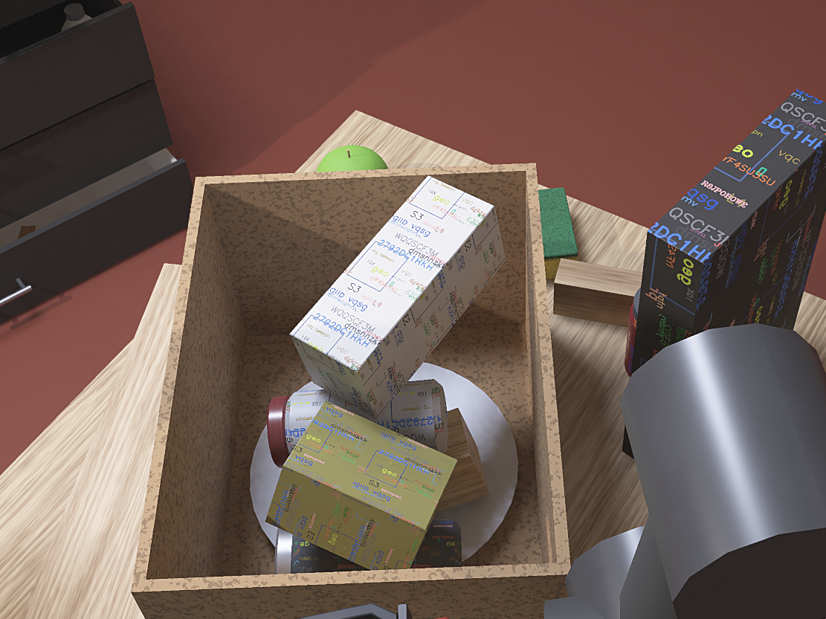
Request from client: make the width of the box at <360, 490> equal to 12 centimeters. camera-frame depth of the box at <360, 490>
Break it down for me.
True size ~ 11.6 cm
Opposite edges: (288, 458), (431, 522)
Size in pixels = sqrt((431 - 288)**2 + (522 - 458)**2) = 157 px
Focal length ~ 1250 px
Depth = focal length * true size / size in pixels = 1250 * 11.6 / 157 = 92.4 cm
